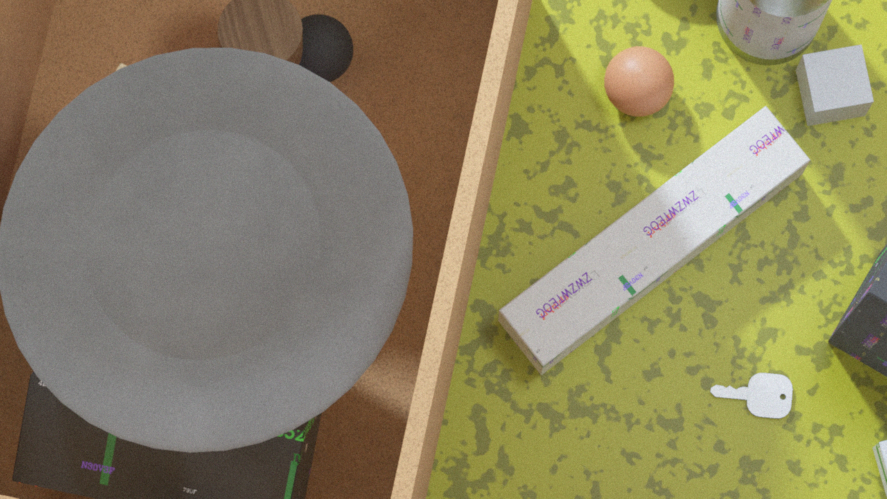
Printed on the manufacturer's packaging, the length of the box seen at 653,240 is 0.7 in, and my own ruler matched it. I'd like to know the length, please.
It looks closer to 0.7 feet, so I'd double-check that 0.7 in.
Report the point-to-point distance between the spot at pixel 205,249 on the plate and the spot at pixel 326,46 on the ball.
about 0.7 feet
